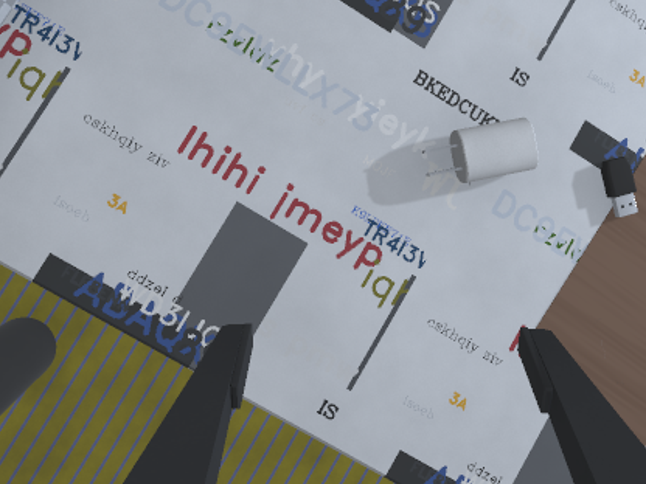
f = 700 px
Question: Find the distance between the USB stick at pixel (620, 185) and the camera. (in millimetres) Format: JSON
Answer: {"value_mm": 392}

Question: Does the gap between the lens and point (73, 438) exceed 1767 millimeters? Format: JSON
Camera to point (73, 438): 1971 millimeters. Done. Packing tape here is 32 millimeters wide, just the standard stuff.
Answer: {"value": true}

